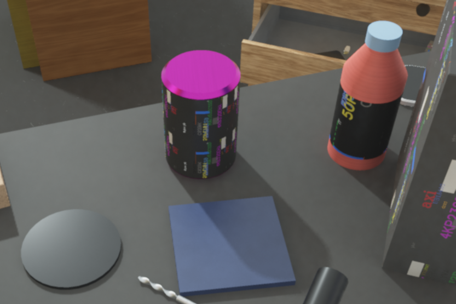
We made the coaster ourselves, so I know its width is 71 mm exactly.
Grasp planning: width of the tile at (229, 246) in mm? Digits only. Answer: 79
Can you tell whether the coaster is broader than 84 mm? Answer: No.
